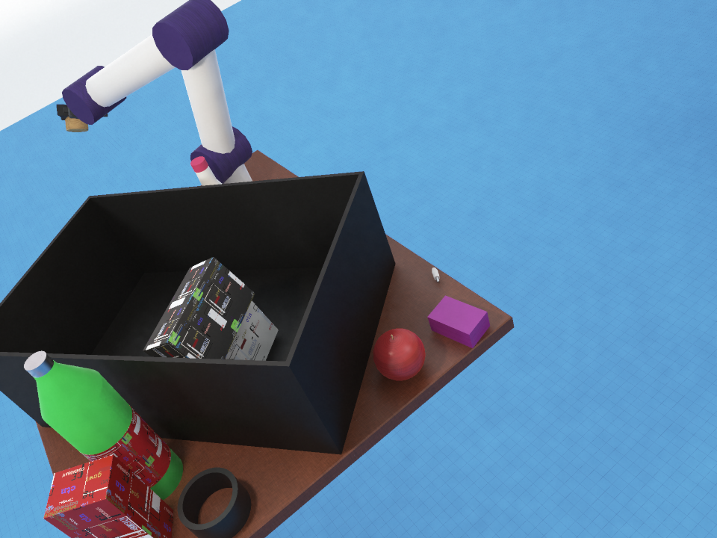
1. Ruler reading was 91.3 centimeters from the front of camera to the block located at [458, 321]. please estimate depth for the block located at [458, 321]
91.3 centimeters
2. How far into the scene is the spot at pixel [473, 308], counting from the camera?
92.4 centimeters
